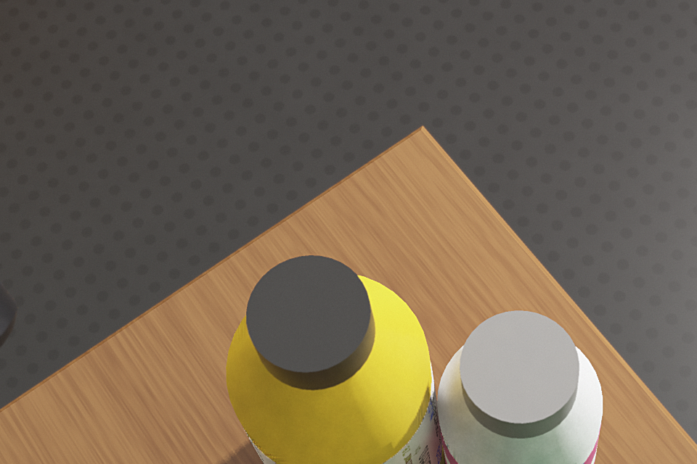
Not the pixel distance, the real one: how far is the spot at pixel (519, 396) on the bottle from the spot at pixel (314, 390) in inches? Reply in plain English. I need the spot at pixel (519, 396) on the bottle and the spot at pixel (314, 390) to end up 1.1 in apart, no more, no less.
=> Somewhere around 2 in.
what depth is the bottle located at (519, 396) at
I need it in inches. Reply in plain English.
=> It's about 14.2 in away.
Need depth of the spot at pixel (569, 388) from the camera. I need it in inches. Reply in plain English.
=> About 14.2 in from the camera.
